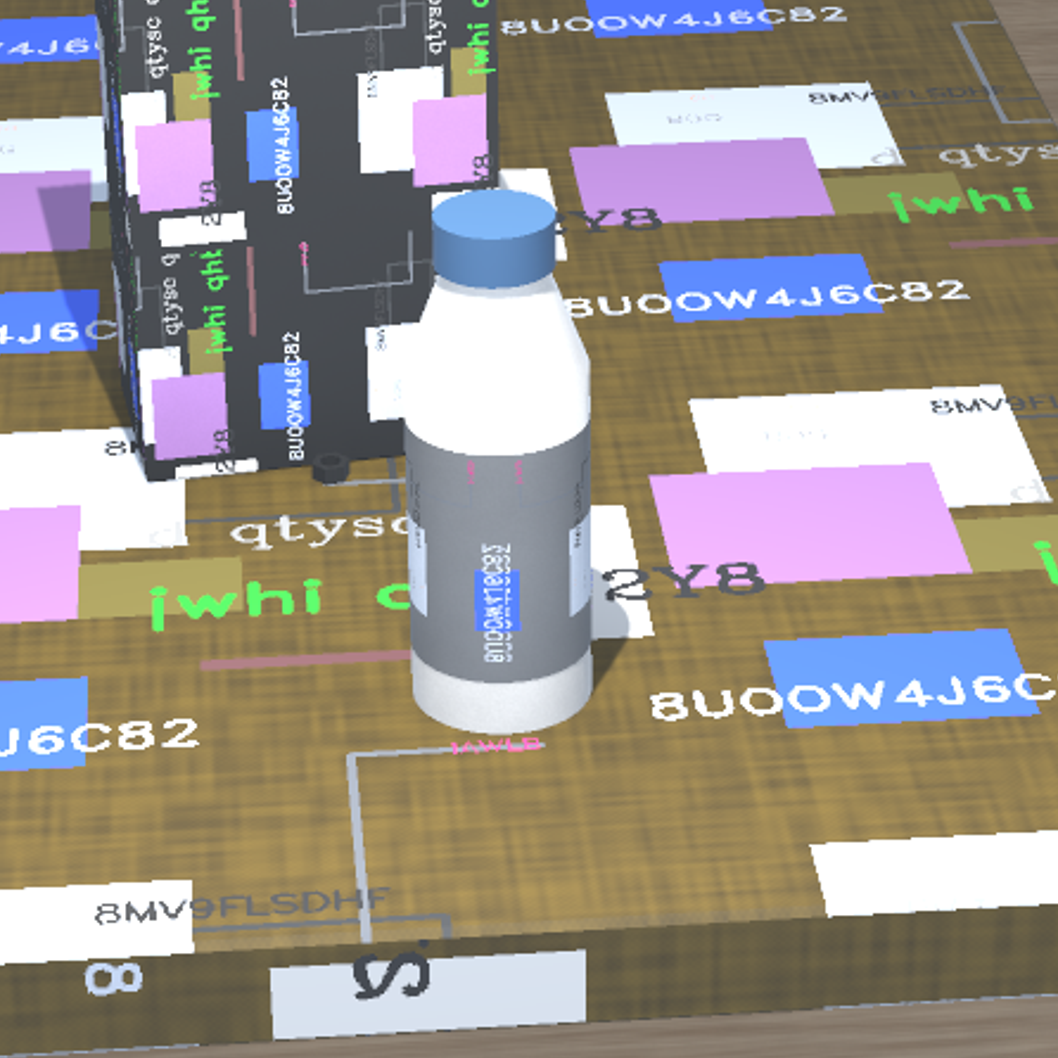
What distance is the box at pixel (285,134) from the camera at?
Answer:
106.6 centimeters
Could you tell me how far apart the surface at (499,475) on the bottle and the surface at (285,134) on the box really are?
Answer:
16.2 centimeters
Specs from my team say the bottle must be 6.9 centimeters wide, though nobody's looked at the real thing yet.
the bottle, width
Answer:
4.5 centimeters
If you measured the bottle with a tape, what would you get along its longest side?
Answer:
13.8 centimeters
